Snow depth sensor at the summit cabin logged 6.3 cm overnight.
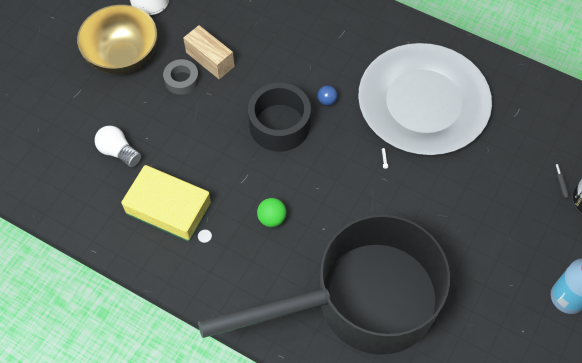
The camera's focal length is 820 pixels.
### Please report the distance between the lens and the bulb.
Around 122.9 cm.

